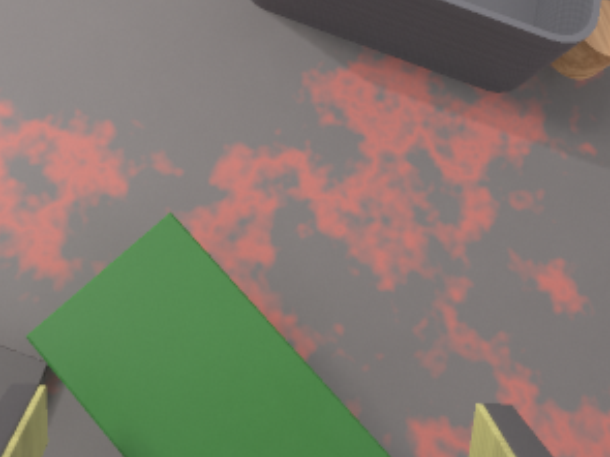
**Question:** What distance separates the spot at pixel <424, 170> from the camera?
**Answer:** 0.249 m

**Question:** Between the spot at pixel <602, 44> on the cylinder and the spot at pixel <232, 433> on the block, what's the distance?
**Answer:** 0.207 m

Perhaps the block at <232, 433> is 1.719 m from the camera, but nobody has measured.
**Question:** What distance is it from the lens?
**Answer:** 0.157 m

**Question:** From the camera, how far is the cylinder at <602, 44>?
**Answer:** 0.256 m

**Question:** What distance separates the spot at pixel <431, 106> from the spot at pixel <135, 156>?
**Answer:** 0.12 m

